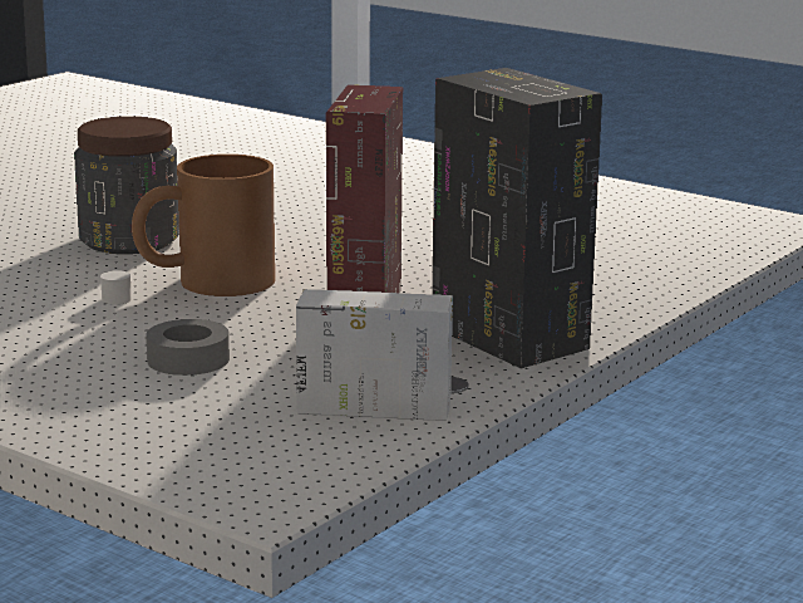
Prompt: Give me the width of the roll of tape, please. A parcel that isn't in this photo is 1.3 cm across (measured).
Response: 5.3 cm

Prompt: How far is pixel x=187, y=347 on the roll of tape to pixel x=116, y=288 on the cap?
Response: 14.8 cm

